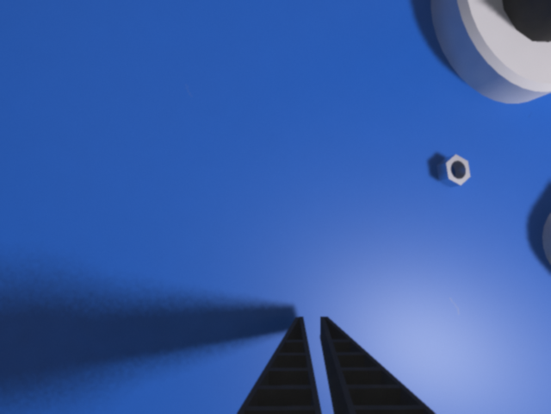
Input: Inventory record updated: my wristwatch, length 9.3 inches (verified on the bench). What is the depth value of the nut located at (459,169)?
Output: It's 7.8 inches away.
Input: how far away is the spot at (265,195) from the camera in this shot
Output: It's about 6.7 inches away.
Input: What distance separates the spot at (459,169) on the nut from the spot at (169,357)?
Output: 6.1 inches
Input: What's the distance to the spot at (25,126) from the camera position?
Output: Roughly 5.7 inches.
